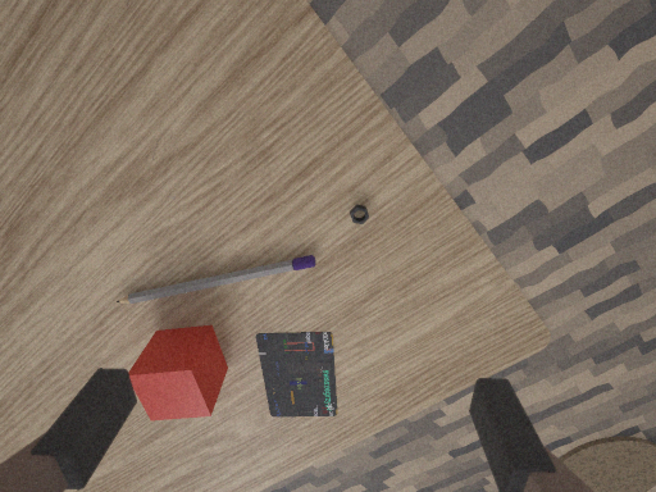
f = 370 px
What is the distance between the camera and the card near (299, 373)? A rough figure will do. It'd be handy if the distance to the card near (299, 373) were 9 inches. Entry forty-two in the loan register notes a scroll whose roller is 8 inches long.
11 inches
